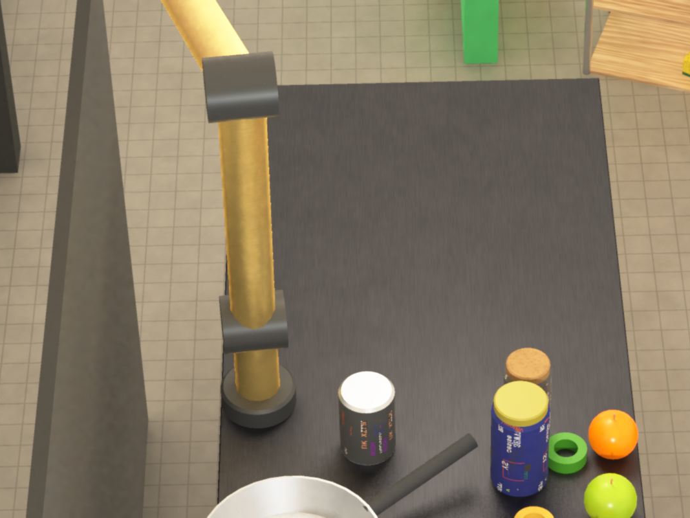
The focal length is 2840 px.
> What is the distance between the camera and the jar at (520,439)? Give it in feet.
11.9
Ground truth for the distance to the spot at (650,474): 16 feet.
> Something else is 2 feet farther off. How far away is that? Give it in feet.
18
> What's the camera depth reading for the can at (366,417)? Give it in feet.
12.5
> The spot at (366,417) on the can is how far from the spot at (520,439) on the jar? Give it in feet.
0.7
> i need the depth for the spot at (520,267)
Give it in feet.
13.6
